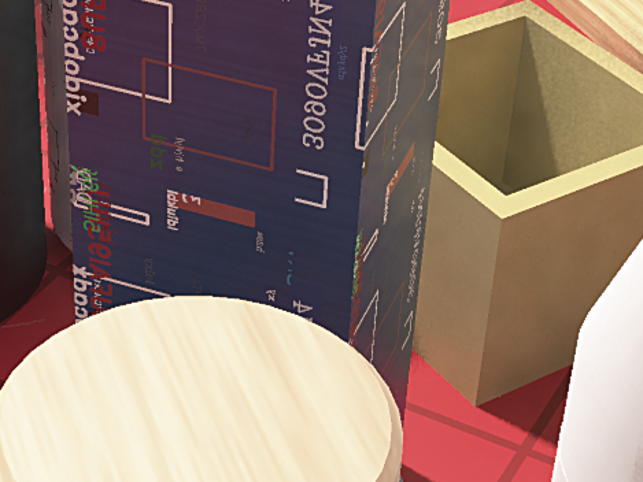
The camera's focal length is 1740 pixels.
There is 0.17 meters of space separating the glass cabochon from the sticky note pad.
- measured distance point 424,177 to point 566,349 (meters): 0.12
